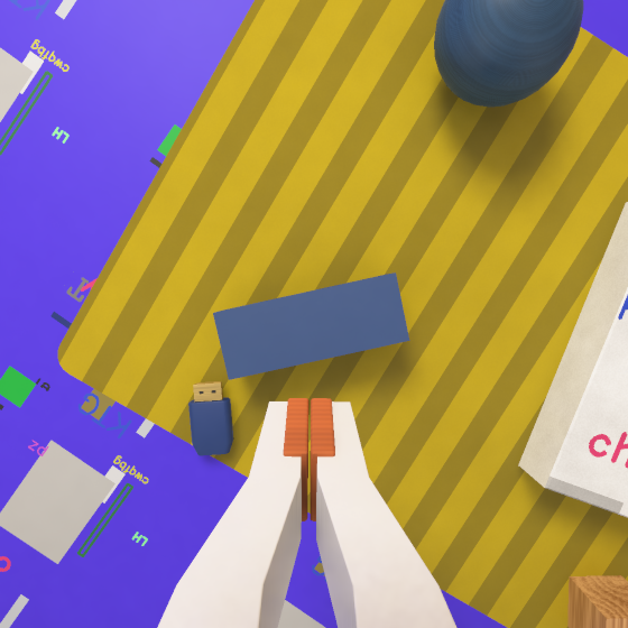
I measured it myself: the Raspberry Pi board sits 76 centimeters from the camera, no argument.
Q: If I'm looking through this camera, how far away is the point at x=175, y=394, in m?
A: 0.213 meters
